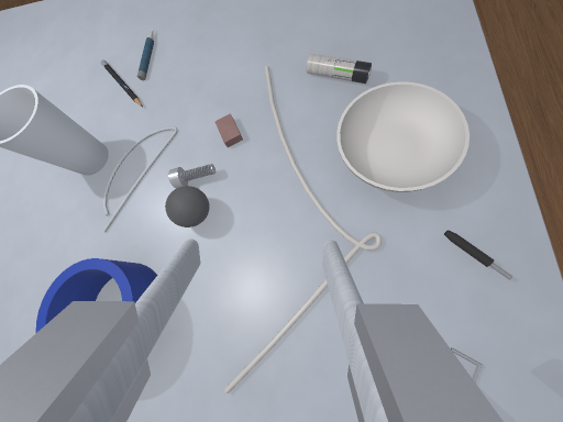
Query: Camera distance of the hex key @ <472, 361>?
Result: 8 in
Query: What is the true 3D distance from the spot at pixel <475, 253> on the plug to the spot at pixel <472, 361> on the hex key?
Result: 3.4 in
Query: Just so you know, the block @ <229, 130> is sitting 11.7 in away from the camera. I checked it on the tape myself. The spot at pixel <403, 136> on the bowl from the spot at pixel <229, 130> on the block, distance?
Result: 7.4 in
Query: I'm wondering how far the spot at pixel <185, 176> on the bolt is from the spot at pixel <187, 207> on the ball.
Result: 2.1 in
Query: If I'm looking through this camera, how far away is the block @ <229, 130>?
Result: 11.7 in
